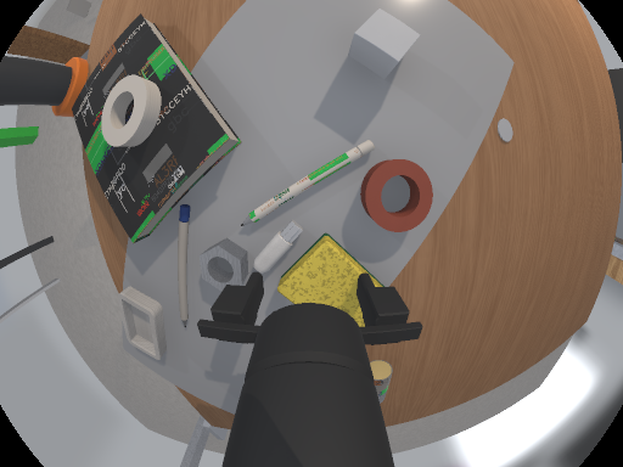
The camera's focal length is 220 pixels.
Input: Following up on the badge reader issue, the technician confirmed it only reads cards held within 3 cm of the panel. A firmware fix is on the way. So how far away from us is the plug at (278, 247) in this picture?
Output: 17.6 cm
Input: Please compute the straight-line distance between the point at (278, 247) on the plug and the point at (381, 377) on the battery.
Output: 18.4 cm
